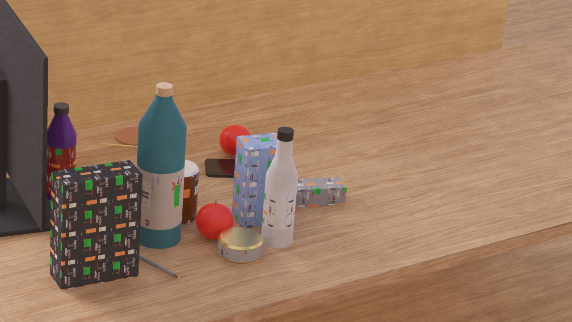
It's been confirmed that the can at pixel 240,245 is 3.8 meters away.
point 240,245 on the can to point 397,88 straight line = 1.21 meters
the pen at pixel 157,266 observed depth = 3.75 meters
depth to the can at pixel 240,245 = 3.8 meters
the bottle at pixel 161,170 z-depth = 3.76 meters
